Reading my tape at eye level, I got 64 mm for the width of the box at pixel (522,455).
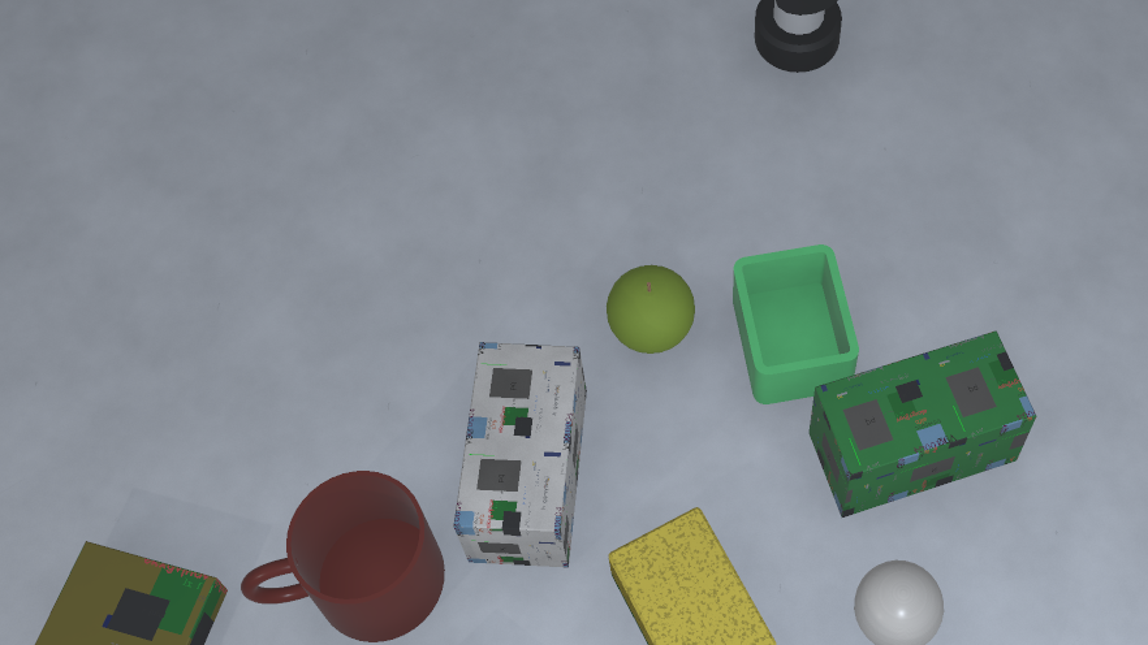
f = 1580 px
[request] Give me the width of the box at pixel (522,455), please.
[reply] 64 mm
